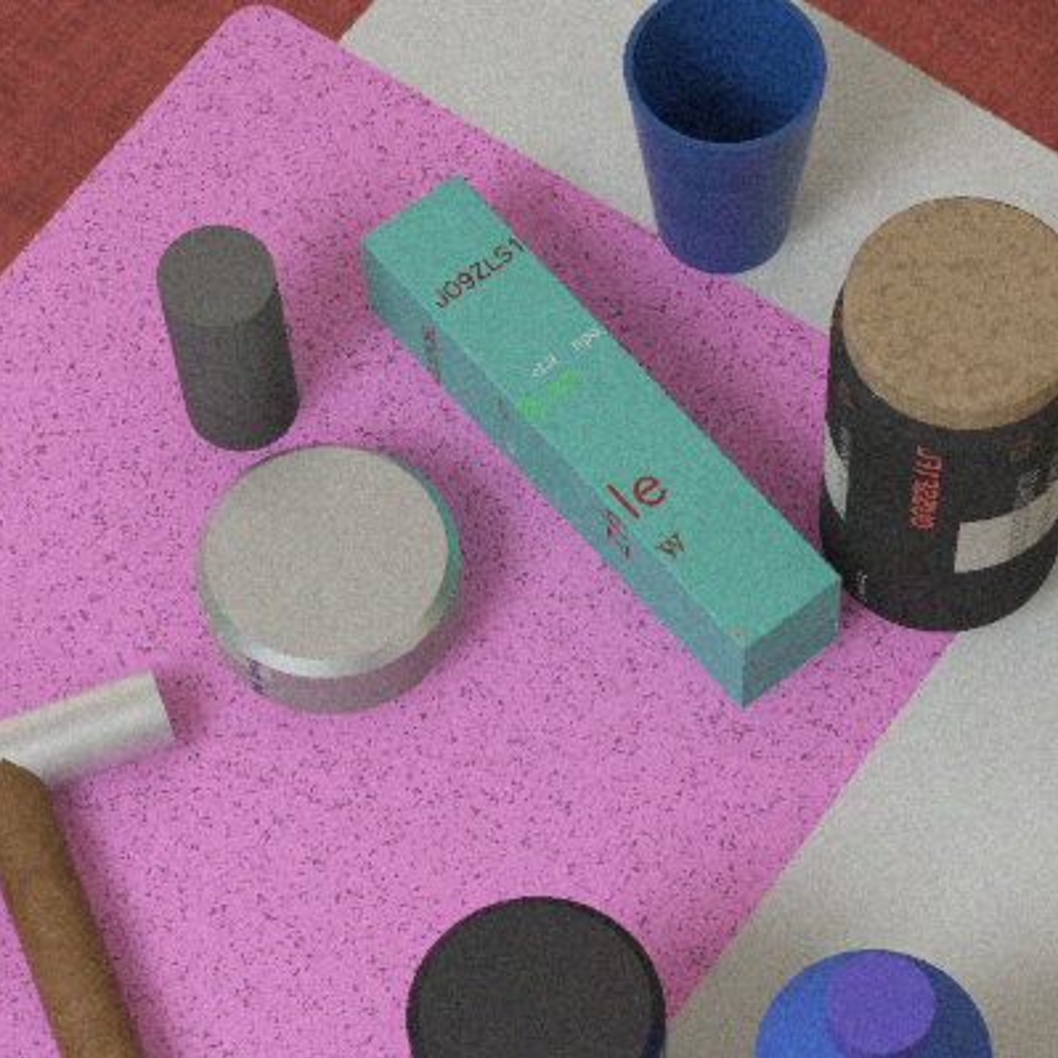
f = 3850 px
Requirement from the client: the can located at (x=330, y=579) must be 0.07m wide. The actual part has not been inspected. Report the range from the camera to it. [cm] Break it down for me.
Physical size: about 8.4 cm
Endpoints: (198, 600), (460, 557)
Size in the image = sqrt((460 - 198)^2 + (600 - 557)^2) = 266 px
Depth = focal length * physical size / size in the image = 3850 * 8.4 / 266 = 121.6 cm
